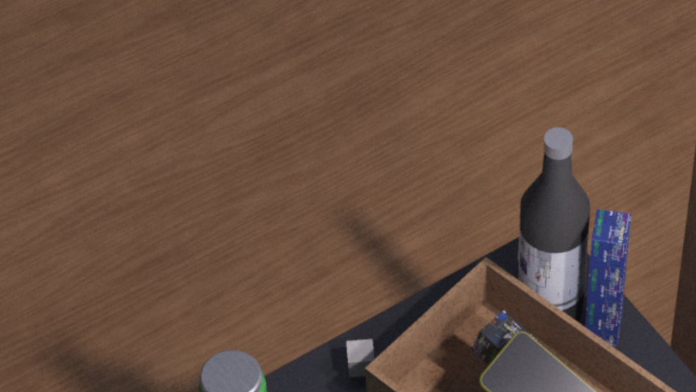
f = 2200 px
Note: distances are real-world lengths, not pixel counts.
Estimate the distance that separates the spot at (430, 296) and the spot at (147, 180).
5ft

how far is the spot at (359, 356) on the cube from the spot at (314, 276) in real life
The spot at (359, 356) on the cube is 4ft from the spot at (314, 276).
4ft

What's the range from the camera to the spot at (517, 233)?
12ft

